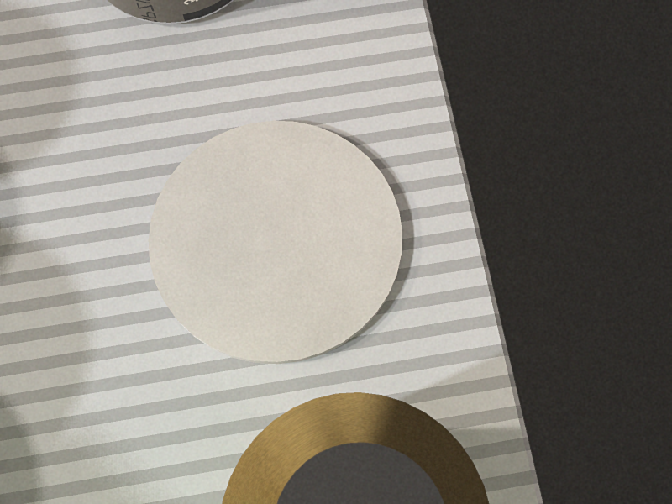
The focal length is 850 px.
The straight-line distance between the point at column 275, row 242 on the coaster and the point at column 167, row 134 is 5.8 cm.
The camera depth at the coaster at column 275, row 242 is 28.6 cm.
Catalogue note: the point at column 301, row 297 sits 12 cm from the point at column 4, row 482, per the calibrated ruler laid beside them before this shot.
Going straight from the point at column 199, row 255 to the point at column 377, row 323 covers 7 cm.
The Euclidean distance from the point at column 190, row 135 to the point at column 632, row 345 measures 97.4 cm.
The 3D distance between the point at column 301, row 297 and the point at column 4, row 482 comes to 12 cm.
